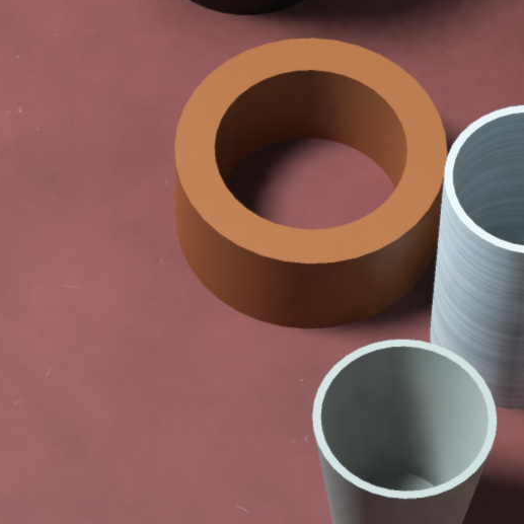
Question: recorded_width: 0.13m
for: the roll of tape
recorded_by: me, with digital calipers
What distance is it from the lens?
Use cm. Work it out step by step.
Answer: Actual span = 13.0 cm (from the question)
Edge pixels: (175, 183), (443, 183)
Span in pixels = 443 - 175 = 268 px
Focal length ≈ 4090 px
Distance from the camera = focal length × actual span / span in pixels = 4090 × 13.0 / 268 = 198.4 cm
